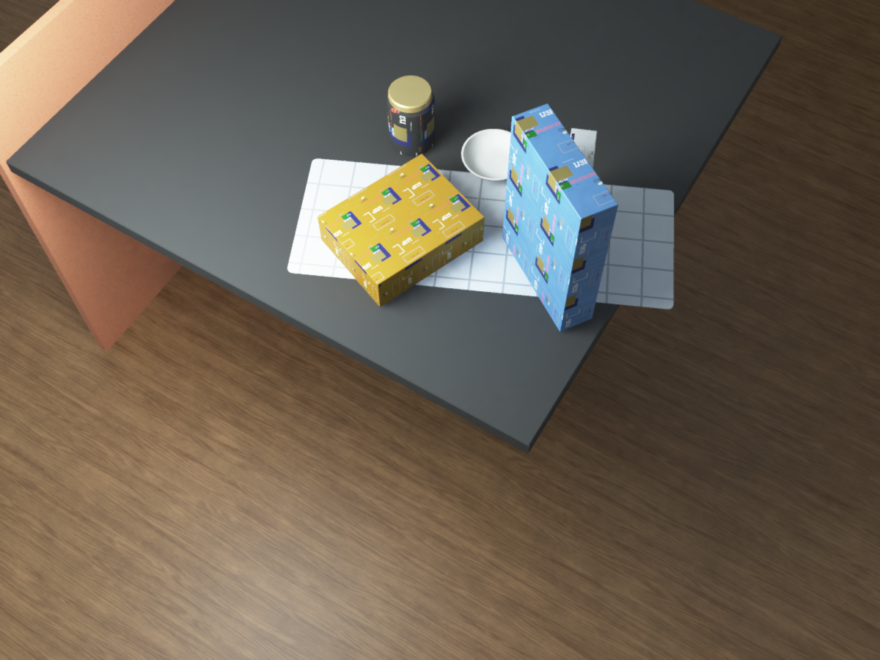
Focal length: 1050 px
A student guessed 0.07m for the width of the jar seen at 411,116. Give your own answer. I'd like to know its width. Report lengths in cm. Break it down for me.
Depth ≈ 172.5 cm
Endpoints: (388, 115), (434, 115)
Size in pixels = 434 - 388 = 46 px
Real size = depth × size in pixels / focal length = 172.5 × 46 / 1050 = 7.6 cm
